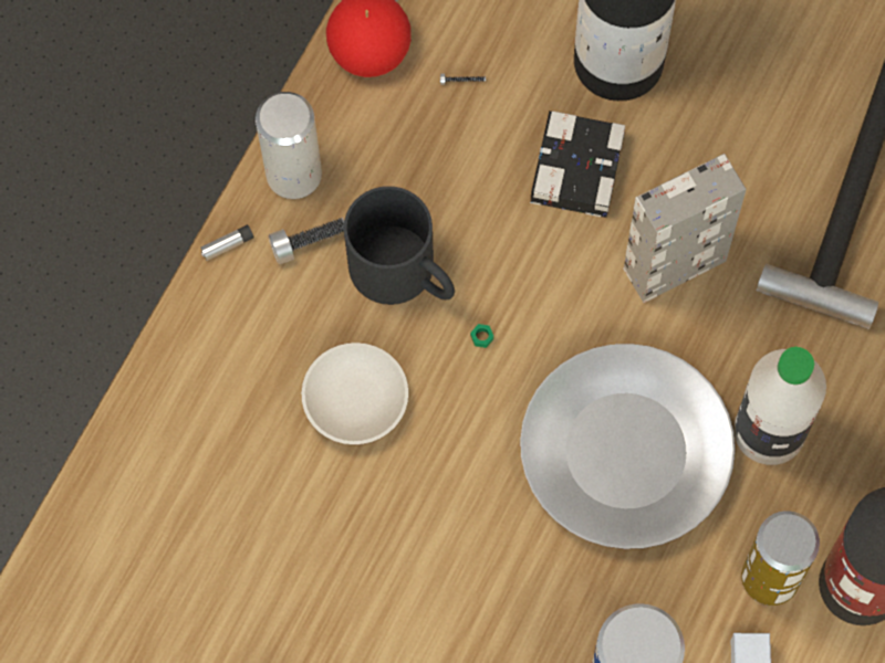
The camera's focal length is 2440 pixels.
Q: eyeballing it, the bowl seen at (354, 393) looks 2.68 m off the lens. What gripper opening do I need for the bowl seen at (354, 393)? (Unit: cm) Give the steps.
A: Depth ≈ 223.2 cm
Edge pixels: (302, 393), (407, 393)
Size in pixels = 407 - 302 = 105 px
Physical size = depth · size in pixels / focal length = 223.2 · 105 / 2440 = 9.6 cm
